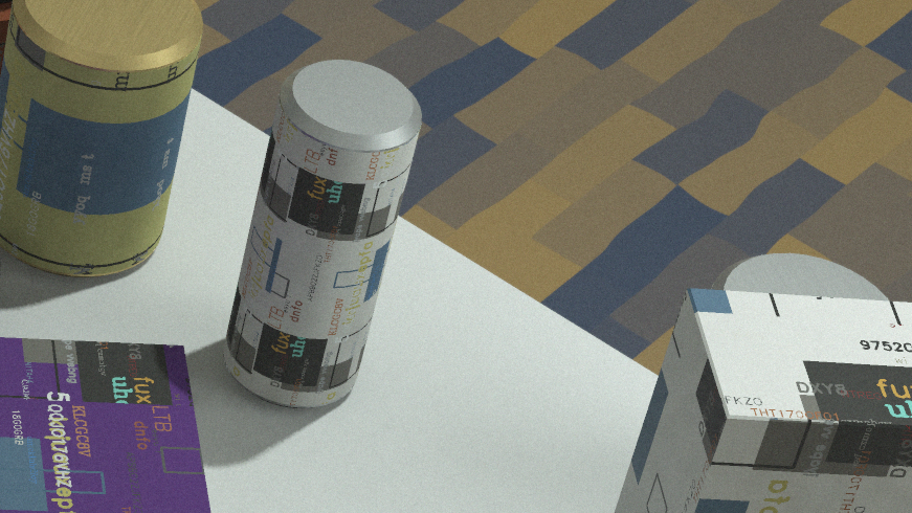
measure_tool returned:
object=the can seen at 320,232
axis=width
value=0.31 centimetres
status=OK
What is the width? Roughly 5 centimetres. The 0.31 centimetres figure must have the wrong number or unit.
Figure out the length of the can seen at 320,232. Looks like 14 centimetres.
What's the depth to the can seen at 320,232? It's 126 centimetres away.
